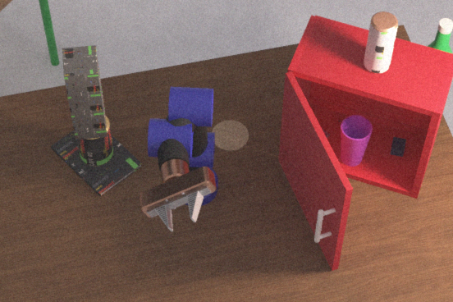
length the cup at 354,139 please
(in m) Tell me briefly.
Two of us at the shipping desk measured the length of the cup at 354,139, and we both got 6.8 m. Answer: It looks closer to 0.11 m, so I'd double-check that 6.8 m.
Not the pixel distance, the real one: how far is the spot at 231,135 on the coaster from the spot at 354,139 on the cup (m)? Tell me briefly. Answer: Somewhere around 0.31 m.
